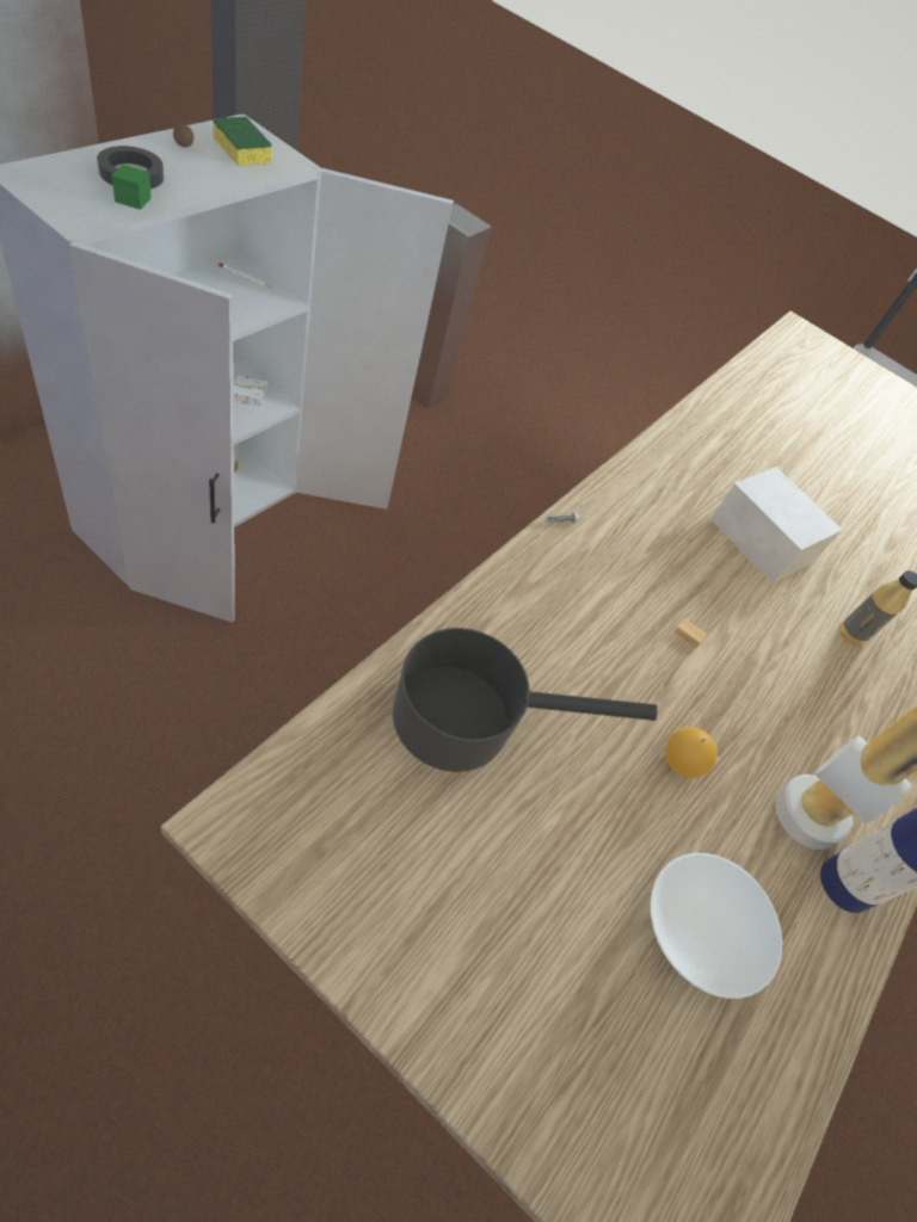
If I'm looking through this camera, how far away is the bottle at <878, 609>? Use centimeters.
128.9 centimetres.
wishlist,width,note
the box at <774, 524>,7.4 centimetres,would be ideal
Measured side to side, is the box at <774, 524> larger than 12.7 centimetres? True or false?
True.
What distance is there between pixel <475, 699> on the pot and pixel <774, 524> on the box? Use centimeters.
62.7 centimetres.
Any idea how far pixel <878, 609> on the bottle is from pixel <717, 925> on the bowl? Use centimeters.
60.5 centimetres.
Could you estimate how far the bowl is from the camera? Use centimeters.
100.5 centimetres.
